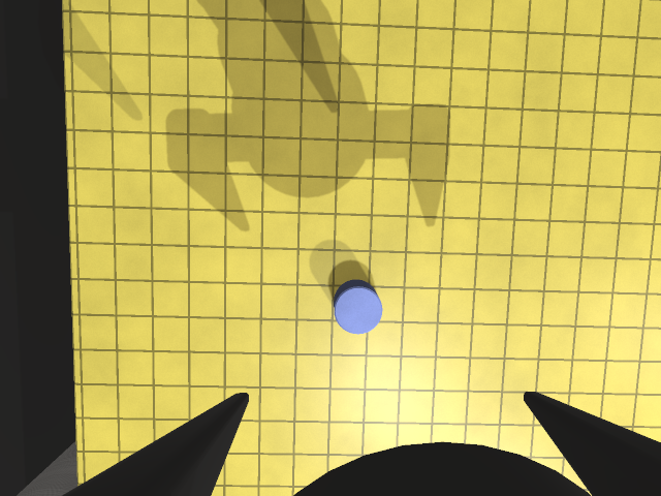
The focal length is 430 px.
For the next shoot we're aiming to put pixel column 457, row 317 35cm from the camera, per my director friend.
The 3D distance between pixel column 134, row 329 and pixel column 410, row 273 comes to 19cm.
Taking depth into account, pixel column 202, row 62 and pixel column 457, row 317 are 23cm apart.
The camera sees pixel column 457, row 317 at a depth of 29cm.
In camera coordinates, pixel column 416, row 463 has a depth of 6cm.
